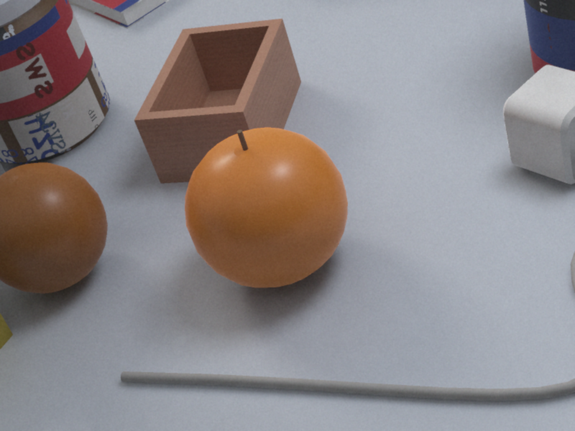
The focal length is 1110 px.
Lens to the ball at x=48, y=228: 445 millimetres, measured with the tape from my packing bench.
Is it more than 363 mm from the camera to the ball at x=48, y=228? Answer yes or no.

yes

